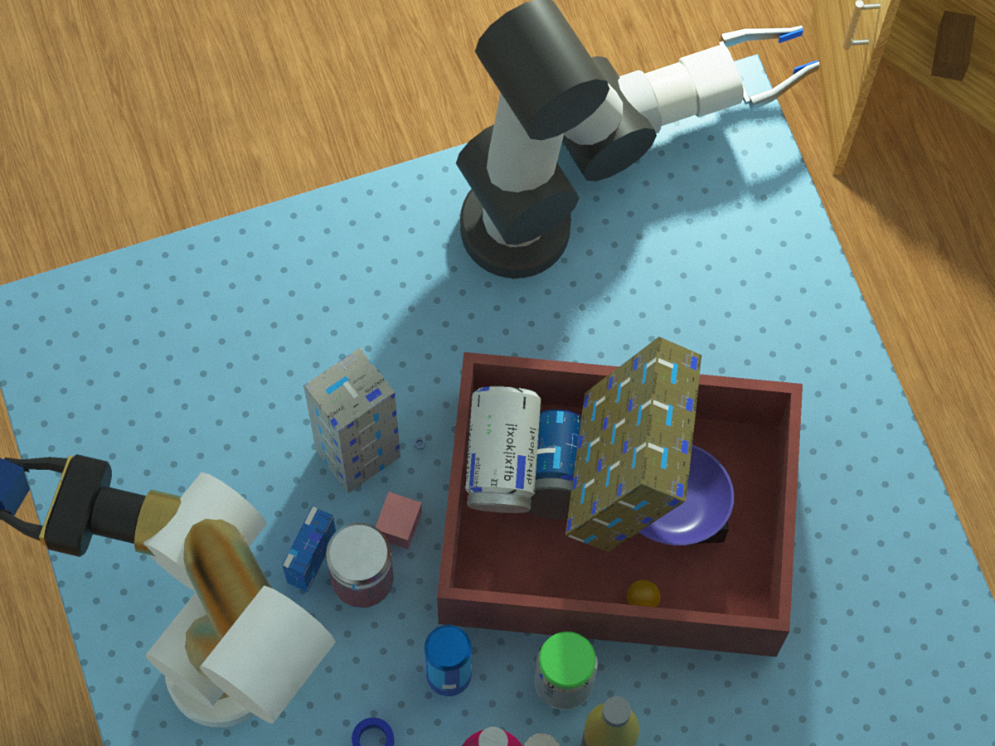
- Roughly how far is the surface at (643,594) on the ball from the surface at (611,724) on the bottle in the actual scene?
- 0.27 metres
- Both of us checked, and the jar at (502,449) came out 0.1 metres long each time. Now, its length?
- 0.1 metres
